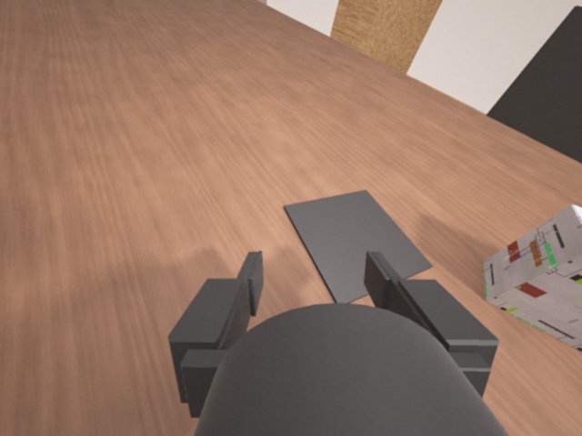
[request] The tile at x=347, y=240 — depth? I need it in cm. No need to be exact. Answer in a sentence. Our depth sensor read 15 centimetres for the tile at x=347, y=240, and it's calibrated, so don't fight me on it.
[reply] It's 15 centimetres away.
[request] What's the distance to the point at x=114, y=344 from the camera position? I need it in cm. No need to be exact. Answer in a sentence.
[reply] The camera is 9 centimetres from the point at x=114, y=344.
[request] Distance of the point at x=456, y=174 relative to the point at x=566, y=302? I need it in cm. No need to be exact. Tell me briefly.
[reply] Straight line: 15 centimetres.
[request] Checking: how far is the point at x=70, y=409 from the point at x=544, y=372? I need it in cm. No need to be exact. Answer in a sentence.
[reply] It comes to 21 centimetres.
